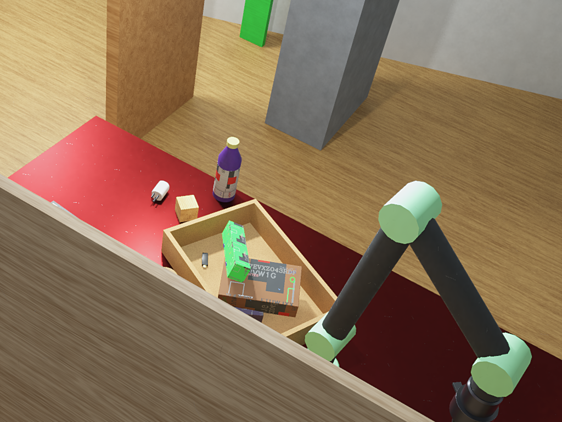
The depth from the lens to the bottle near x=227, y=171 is 6 feet.
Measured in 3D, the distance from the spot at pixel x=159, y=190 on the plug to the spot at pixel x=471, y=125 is 8 feet.
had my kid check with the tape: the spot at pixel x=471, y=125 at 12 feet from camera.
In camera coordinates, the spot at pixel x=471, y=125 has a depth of 12 feet.
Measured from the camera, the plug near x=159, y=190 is 6 feet away.
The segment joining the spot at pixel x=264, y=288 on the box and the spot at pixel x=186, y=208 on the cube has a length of 1 foot.
